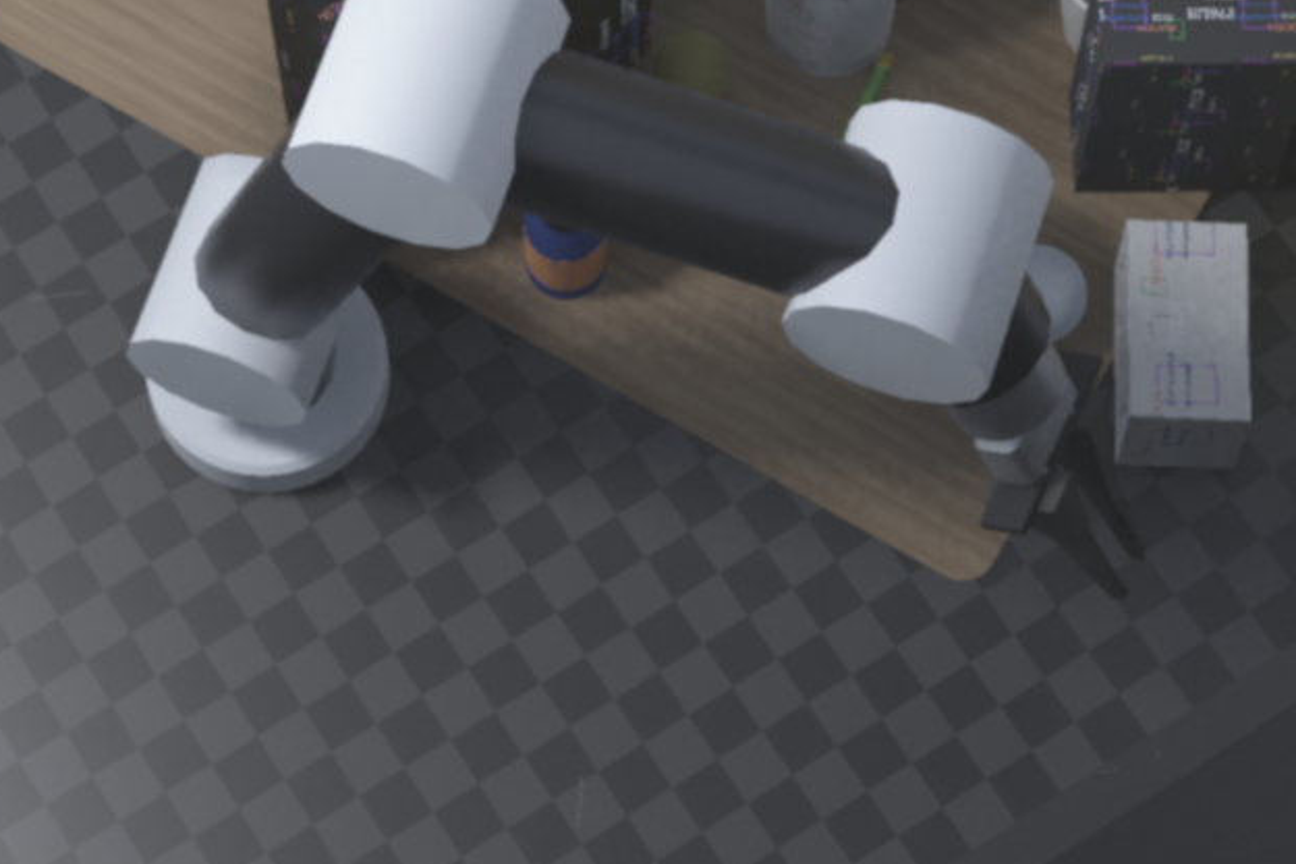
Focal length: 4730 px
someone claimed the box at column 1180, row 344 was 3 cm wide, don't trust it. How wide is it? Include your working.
Depth ≈ 242.1 cm
Endpoints: (1117, 344), (1247, 343)
Size in pixels = √((1247 − 1117)² + (344 − 343)²) = 130 px
Real size = depth × size in pixels / focal length = 242.1 × 130 / 4730 = 6.7 cm
